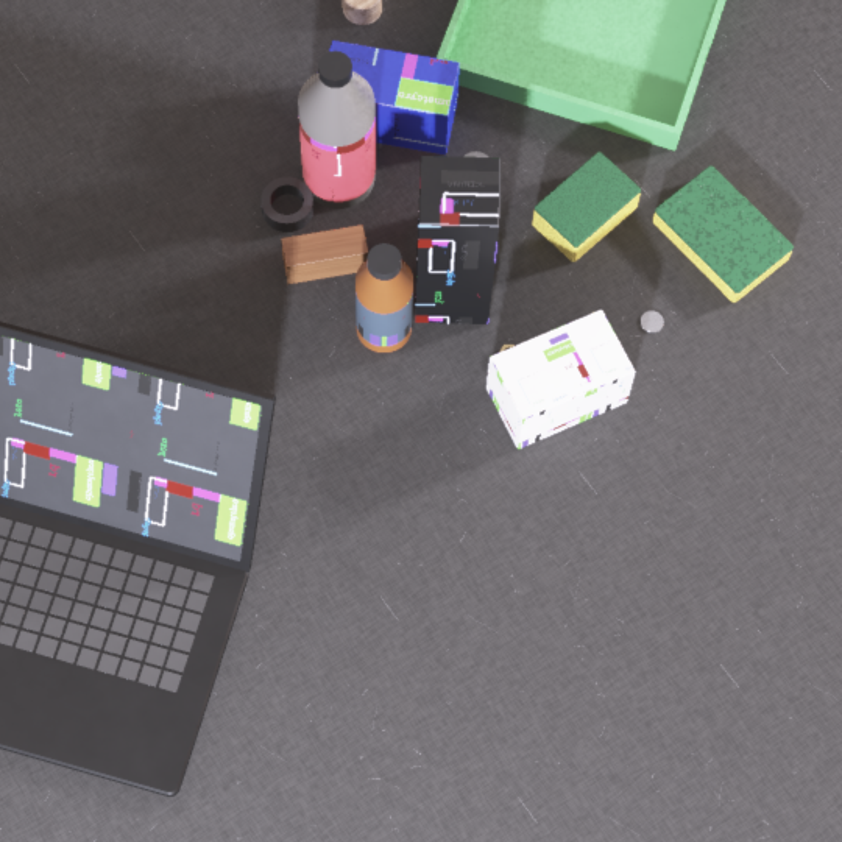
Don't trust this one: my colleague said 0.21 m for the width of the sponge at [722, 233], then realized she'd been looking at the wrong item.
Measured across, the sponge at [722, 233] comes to 0.08 m.
